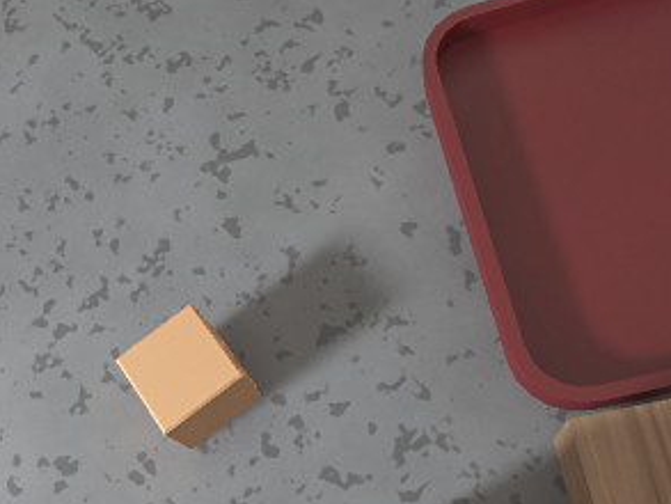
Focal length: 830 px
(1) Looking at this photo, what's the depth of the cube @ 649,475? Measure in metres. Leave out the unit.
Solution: 0.286
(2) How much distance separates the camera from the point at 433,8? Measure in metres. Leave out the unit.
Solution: 0.423
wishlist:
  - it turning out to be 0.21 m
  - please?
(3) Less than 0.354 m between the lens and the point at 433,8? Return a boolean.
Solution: False
